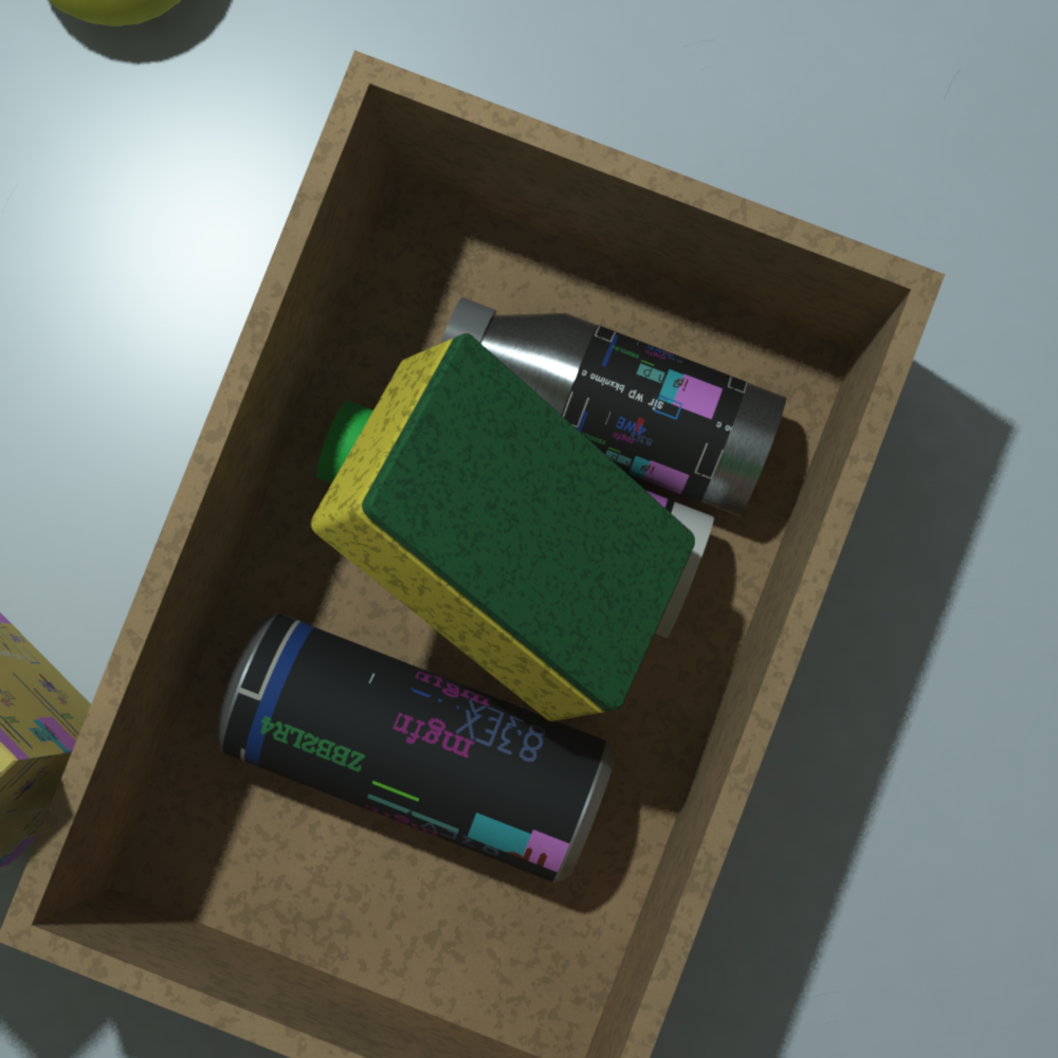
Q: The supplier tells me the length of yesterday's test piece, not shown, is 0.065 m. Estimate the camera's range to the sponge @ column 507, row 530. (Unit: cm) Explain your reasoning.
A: True span ≈ 11.5 cm
Opposite edges: (370, 415), (650, 640)
Apparent span = sqrt((650 - 370)^2 + (640 - 415)^2) = 359 px
Focal length ≈ 2040 px
Depth = focal length * true span / apparent span = 2040 * 11.5 / 359 = 65.3 cm
